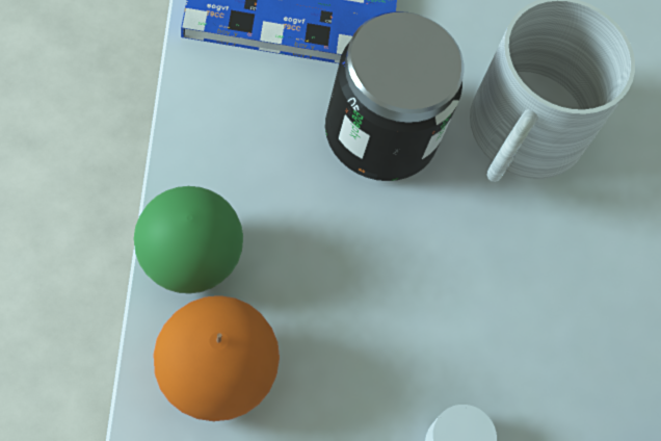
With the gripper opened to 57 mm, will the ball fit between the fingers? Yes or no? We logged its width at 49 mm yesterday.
Yes

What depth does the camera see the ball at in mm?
506 mm

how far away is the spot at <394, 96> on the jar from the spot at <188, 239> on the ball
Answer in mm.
116 mm

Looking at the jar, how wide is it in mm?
59 mm

